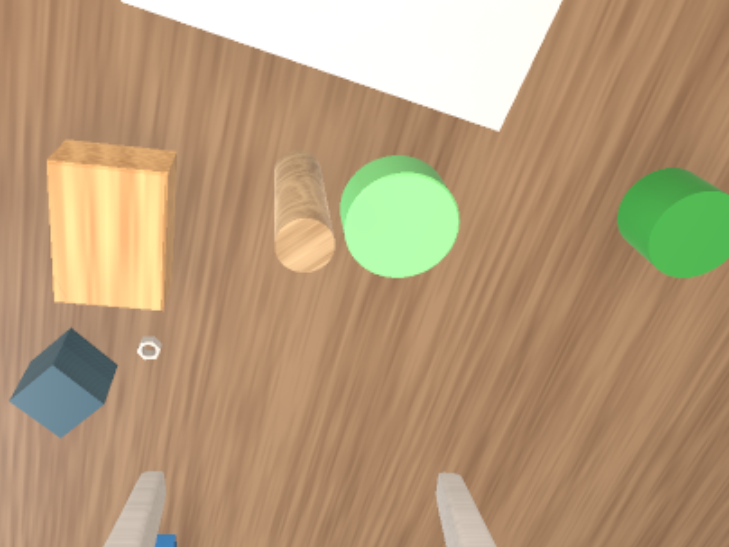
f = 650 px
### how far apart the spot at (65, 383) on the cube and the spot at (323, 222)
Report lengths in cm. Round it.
About 15cm.

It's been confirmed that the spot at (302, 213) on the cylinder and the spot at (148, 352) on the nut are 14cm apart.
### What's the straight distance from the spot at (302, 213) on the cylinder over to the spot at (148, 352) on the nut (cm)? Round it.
14cm.

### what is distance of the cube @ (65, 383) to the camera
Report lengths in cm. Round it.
About 28cm.

